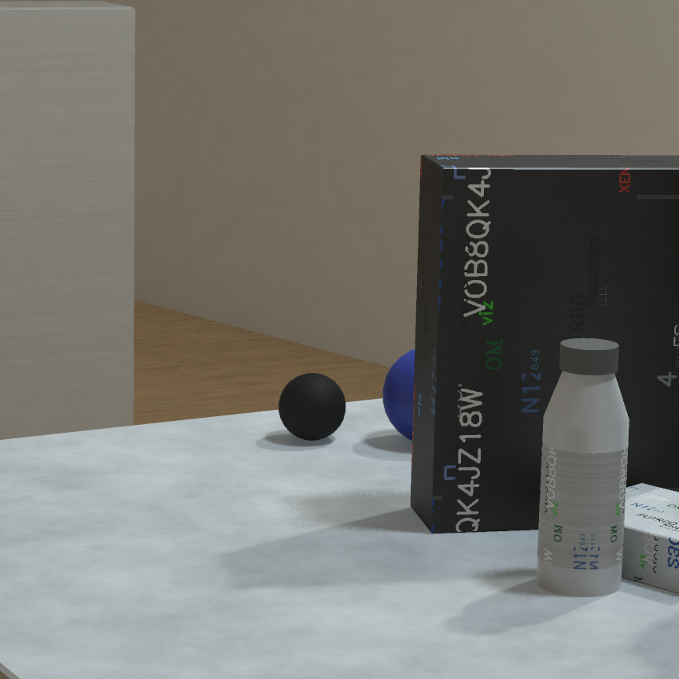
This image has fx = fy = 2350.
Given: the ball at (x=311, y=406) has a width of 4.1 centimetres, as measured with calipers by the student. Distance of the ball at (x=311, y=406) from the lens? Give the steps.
Real size ≈ 4.1 cm (from the question)
Opposite edges: (289, 429), (335, 383)
Size in the image = √((335 − 289)² + (429 − 383)²) = 65 px
Distance = focal length × real size ÷ size in the image = 2350 × 4.1 ÷ 65 = 148.2 cm
